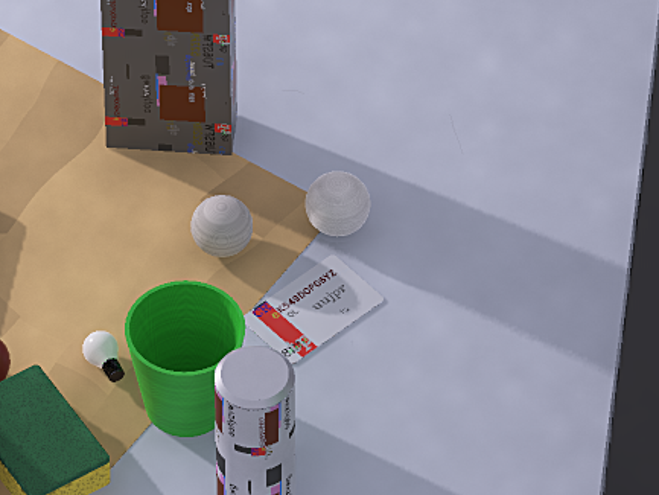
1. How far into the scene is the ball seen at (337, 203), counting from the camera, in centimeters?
496 cm from the camera.
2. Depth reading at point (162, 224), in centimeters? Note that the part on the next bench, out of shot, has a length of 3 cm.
500 cm.
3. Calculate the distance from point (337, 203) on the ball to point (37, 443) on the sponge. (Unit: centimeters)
Straight line: 28 cm.
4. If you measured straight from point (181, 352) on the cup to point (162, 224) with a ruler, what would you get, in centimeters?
It's about 13 cm.
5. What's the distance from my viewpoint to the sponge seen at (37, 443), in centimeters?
Its depth is about 484 cm.
